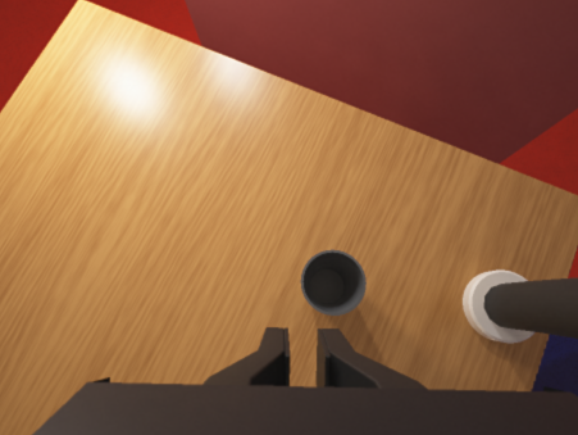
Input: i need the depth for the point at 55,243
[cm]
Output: 51.9cm
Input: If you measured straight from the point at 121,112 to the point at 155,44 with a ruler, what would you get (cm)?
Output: 13.1cm
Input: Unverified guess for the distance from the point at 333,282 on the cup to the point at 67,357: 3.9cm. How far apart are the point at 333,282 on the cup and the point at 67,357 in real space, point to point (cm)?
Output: 37.5cm
